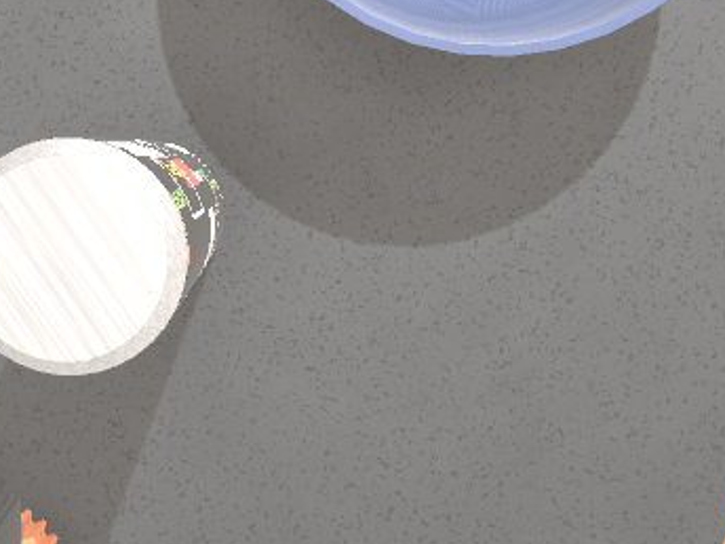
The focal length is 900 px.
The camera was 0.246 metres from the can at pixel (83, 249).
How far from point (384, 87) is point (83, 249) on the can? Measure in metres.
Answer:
0.211
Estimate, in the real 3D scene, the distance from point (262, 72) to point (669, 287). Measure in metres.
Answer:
0.217
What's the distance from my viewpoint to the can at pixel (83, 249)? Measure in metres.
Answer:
0.246
